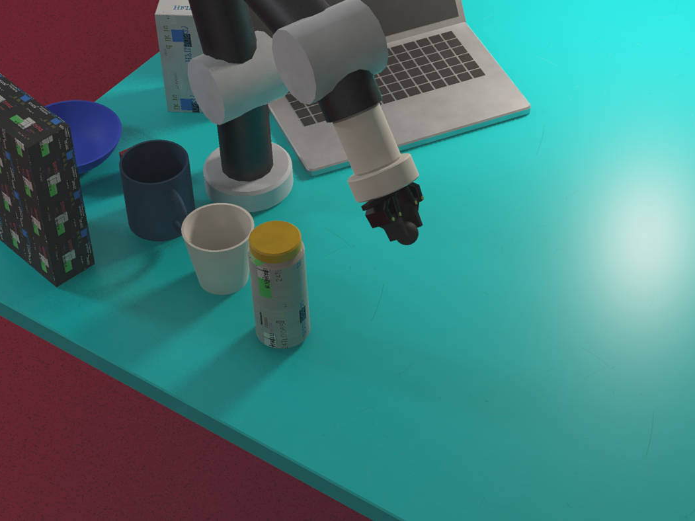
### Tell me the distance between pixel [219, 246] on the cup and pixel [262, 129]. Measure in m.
Approx. 0.16 meters

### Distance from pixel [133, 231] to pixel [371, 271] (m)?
Approx. 0.31 meters

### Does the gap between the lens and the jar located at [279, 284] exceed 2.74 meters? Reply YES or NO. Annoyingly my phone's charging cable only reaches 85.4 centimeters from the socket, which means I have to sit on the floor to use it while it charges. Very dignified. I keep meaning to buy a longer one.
NO

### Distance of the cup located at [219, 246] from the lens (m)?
Approx. 2.2 meters

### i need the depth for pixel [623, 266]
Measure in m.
Approx. 2.19 meters

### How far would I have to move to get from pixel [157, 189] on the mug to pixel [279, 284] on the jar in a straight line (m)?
Approx. 0.25 meters

